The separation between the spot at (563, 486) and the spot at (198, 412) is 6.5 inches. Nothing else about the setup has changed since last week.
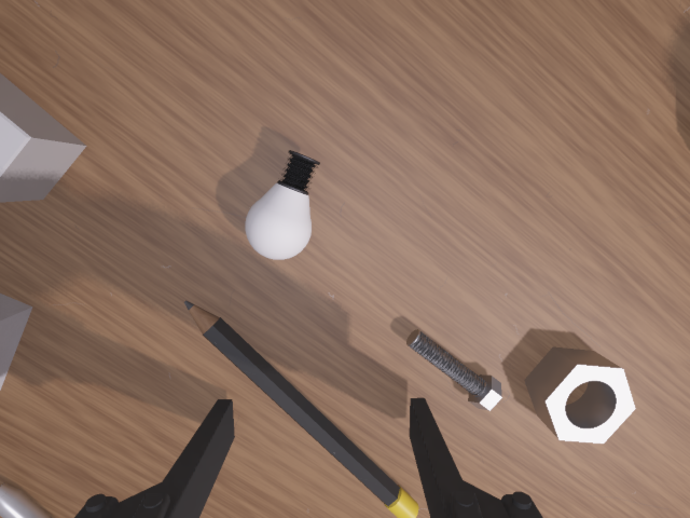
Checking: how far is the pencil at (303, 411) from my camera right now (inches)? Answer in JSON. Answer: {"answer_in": 6.2}
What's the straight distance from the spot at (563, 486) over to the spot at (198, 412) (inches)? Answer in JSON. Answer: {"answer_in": 6.5}
